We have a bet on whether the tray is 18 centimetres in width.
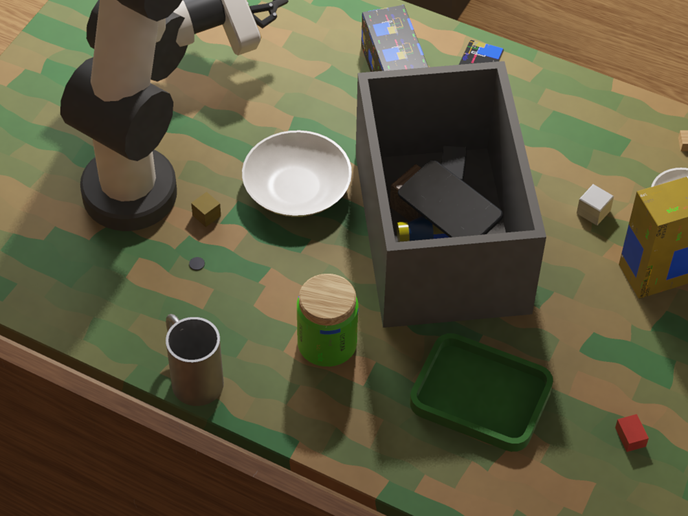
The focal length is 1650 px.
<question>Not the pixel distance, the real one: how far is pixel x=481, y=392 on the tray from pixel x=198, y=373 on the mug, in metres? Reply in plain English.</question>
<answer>The distance from pixel x=481, y=392 on the tray to pixel x=198, y=373 on the mug is 0.37 m.</answer>
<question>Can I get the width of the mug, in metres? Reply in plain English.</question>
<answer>Width-wise, the mug comes in at 0.07 m.</answer>
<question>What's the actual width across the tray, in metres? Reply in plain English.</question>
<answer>The span of the tray from edge to edge is 0.16 m.</answer>
